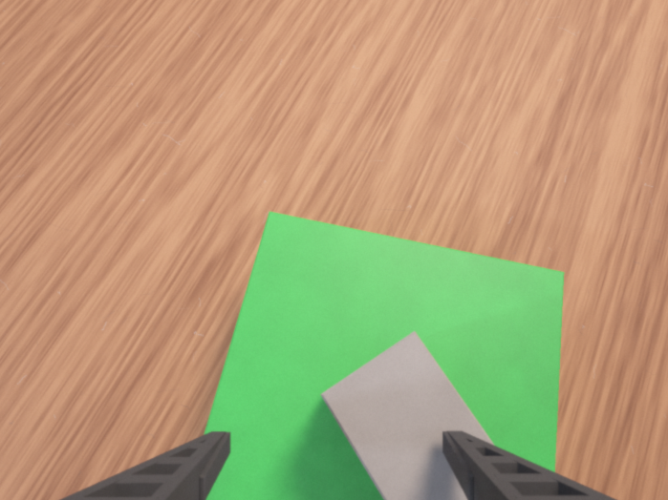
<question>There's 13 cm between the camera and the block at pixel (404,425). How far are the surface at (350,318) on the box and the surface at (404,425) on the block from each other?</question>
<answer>I get 5.8 cm.</answer>
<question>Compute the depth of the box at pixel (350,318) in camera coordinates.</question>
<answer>Depth: 18.1 cm.</answer>
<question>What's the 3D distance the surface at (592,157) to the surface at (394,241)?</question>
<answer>It comes to 16.6 cm.</answer>
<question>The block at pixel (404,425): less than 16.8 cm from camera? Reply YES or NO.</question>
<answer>YES.</answer>
